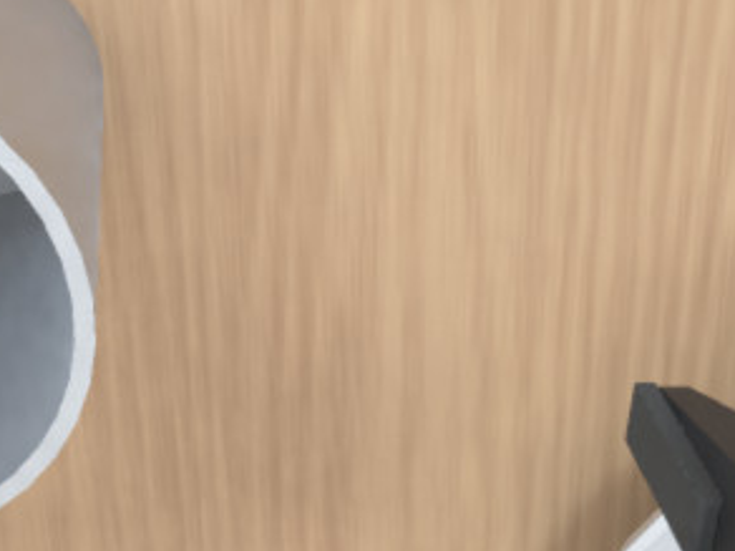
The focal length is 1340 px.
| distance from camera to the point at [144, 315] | 31.3 cm |
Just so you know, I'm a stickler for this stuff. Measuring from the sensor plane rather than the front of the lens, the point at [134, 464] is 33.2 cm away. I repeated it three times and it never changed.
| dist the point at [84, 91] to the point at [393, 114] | 7.7 cm |
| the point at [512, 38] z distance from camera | 28.8 cm |
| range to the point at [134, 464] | 33.2 cm |
